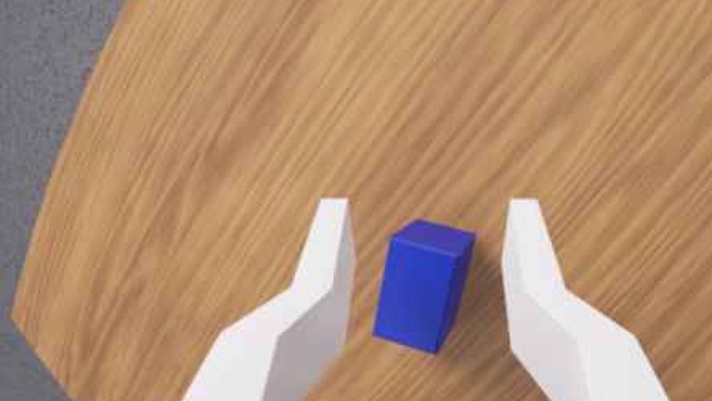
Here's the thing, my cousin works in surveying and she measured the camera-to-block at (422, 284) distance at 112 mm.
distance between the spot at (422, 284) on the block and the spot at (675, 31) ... 84 mm
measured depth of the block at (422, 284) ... 112 mm
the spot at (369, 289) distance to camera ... 142 mm
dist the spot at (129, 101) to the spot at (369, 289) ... 102 mm
